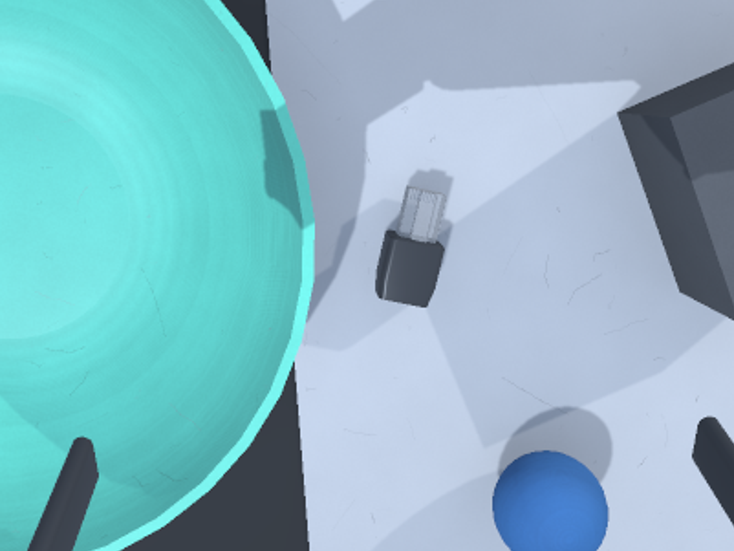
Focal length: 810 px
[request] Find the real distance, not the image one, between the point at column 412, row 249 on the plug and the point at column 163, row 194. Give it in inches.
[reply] Around 3 in.
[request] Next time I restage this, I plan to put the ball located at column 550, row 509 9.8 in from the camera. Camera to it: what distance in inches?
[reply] Somewhere near 9.7 in.
